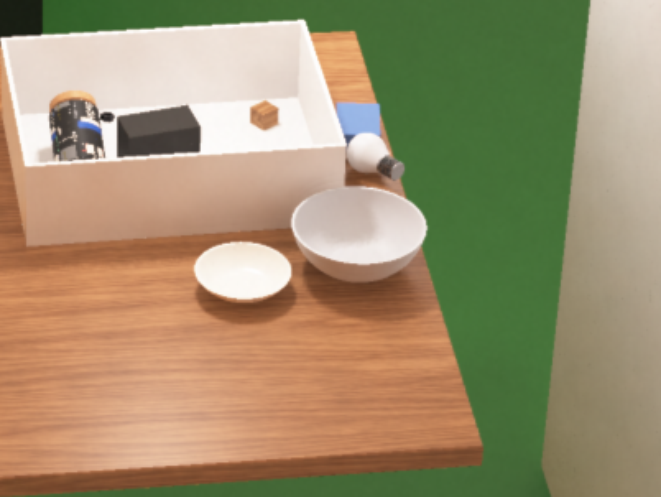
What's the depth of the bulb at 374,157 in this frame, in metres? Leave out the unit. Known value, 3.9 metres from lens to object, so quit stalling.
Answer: 3.9
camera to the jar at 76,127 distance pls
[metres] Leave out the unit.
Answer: 3.85
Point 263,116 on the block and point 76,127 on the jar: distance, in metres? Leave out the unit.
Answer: 0.26
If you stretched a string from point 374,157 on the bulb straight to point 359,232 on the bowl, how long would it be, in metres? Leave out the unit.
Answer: 0.13
